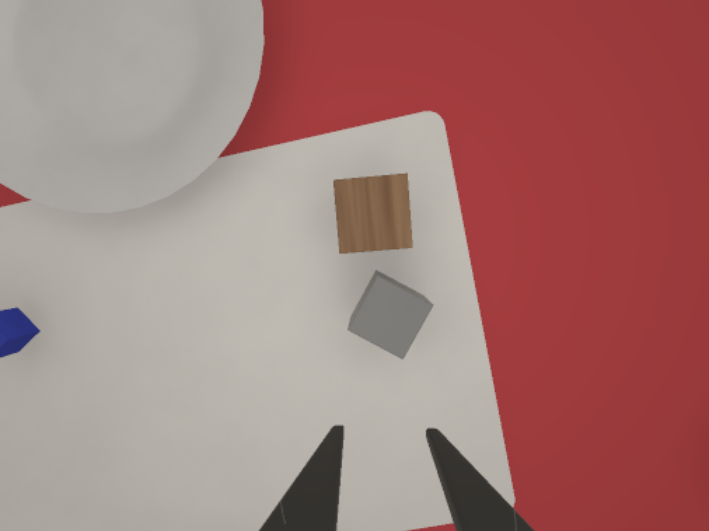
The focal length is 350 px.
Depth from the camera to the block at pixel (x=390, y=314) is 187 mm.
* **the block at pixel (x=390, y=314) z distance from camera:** 187 mm
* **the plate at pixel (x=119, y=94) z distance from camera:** 215 mm
